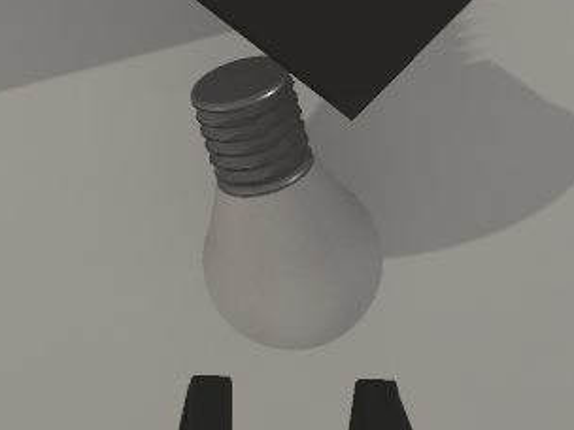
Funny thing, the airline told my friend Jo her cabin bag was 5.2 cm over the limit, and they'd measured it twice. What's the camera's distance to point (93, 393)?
Estimated at 20.6 cm.
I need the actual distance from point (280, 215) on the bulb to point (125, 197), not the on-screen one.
I get 4 cm.
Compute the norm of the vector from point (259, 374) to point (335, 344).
Just about 1.8 cm.
